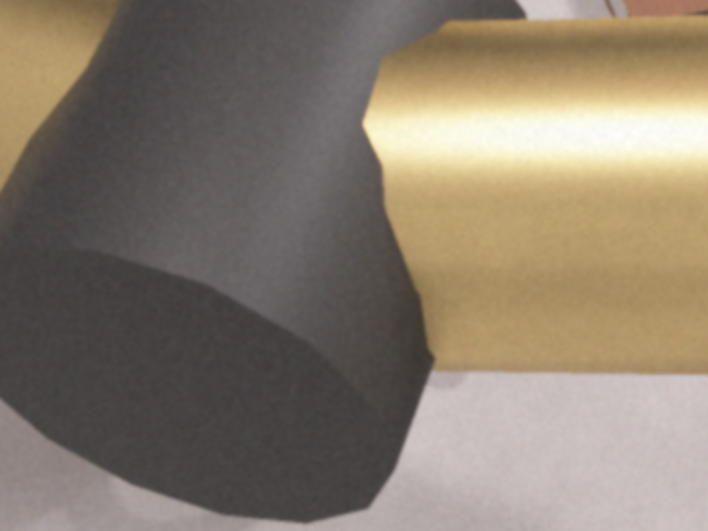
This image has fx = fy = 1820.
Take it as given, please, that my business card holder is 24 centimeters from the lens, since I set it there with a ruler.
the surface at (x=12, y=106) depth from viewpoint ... 33.2 centimeters
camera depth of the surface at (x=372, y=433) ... 30.7 centimeters
